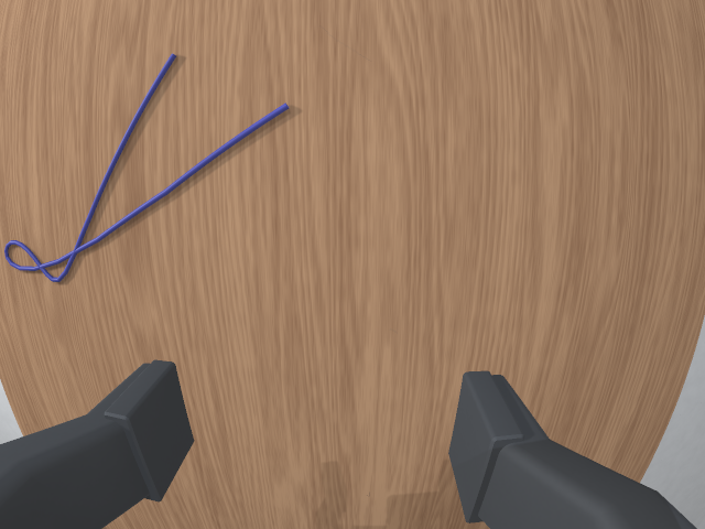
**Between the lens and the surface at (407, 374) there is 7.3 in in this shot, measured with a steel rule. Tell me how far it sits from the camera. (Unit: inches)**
7.3

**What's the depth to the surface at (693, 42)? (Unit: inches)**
5.2

